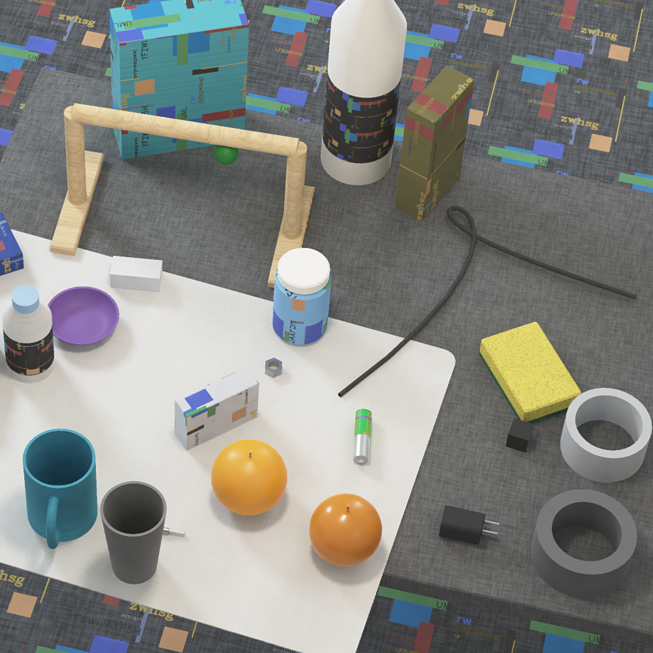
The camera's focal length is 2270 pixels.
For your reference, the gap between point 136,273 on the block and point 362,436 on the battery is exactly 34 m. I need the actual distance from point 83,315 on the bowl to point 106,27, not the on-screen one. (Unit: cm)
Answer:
125 cm
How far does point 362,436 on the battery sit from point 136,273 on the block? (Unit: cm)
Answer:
I think there's been a mix-up: it looks like 34 cm, not 34 m.
